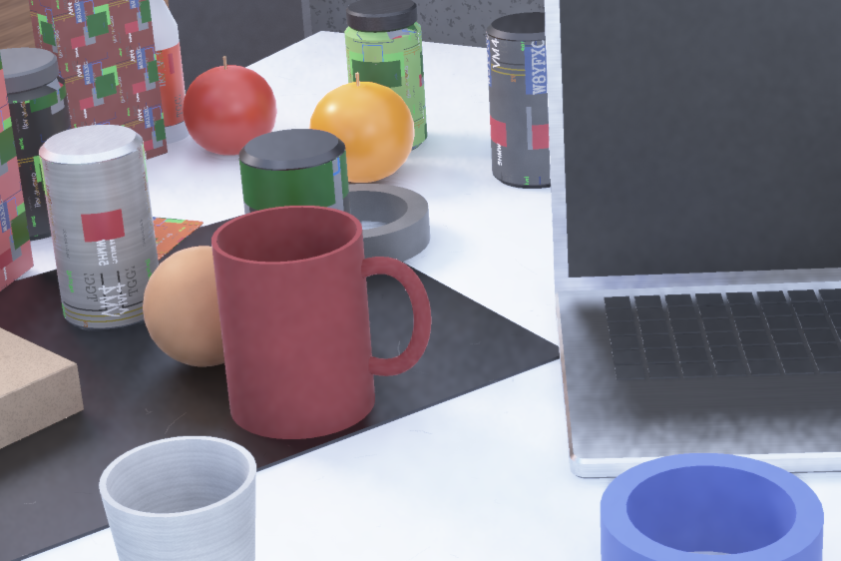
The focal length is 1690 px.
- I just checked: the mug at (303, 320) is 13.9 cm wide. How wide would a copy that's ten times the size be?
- 139 cm
